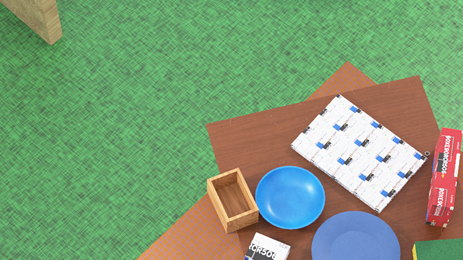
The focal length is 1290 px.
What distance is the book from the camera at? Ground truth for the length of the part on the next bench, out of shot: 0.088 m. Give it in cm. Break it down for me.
True size ≈ 23.1 cm
Endpoints: (314, 119), (403, 186)
Size in the image = √((403 - 314)² + (186 - 119)²) = 111 px
Depth = focal length · true size / size in the image = 1290 · 23.1 / 111 = 268.5 cm
